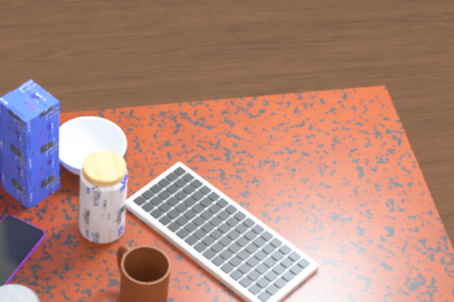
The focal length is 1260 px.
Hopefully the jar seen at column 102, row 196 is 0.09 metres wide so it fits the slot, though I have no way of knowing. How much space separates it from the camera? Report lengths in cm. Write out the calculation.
True size ~ 6.9 cm
Edge pixels: (80, 196), (125, 196)
Apparent size = 125 - 80 = 45 px
Depth = focal length * true size / apparent size = 1260 * 6.9 / 45 = 193.2 cm
